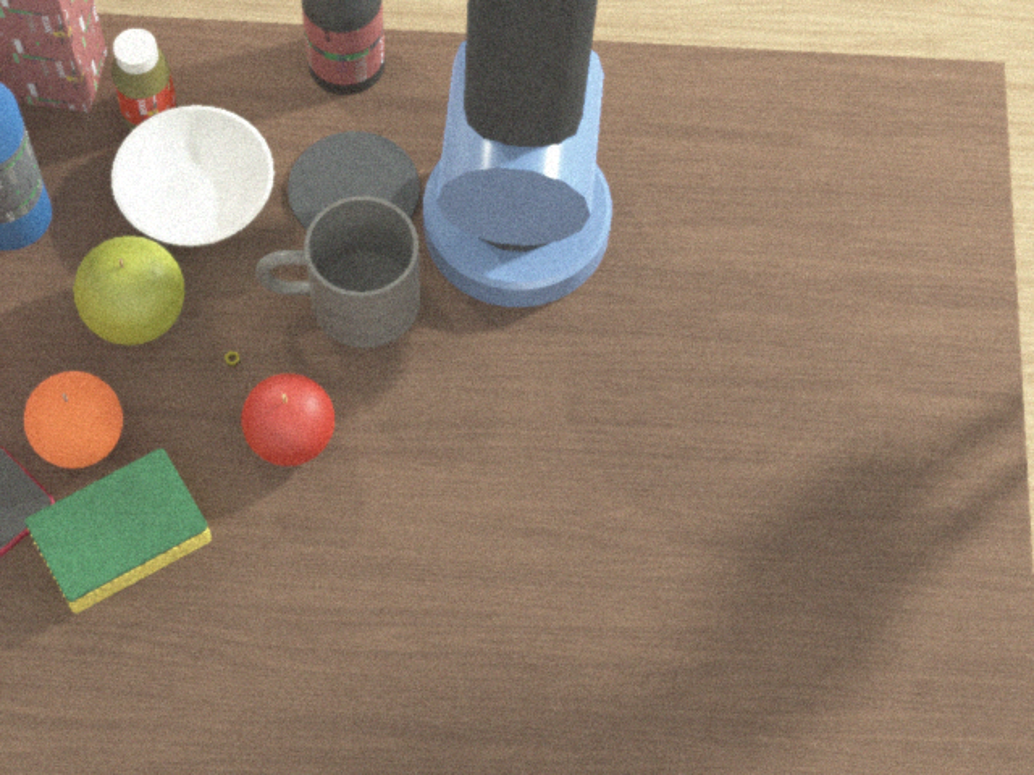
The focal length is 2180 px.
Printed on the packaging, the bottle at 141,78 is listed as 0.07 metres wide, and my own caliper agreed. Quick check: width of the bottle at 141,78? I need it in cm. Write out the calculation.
Physical size ≈ 7.0 cm (given)
There's nothing to calculate: the width is 7.0 cm.
